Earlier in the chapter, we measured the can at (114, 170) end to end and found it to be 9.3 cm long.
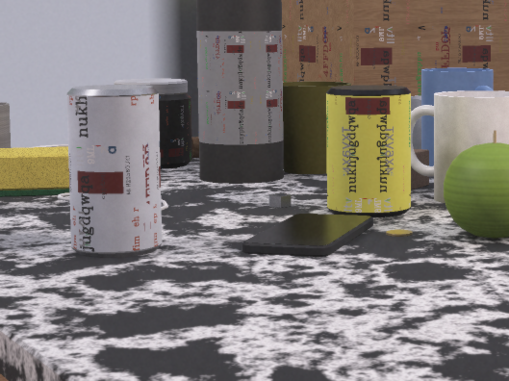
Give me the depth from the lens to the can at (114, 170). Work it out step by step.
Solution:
Actual size = 9.3 cm (as stated)
Edges: (112, 84), (117, 257)
Apparent size = sqrt((117 - 112)^2 + (257 - 84)^2) = 173 px
Focal length: about 1300 px
Depth = focal length * actual size / apparent size = 1300 * 9.3 / 173 = 69.9 cm
